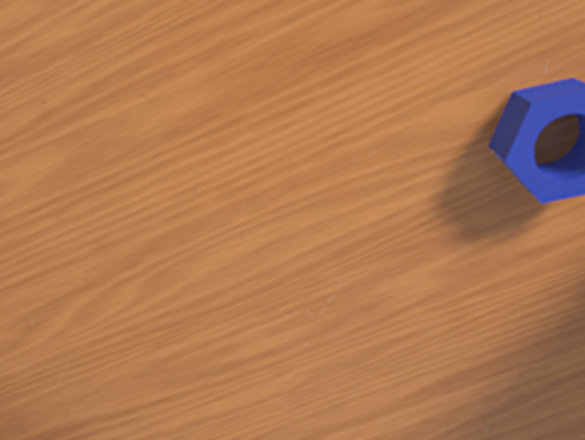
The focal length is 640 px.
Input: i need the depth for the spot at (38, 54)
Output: 19.5 cm.
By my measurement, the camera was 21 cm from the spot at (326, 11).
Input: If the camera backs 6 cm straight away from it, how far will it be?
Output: 27 cm.
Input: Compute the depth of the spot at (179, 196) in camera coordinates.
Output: 23.3 cm.
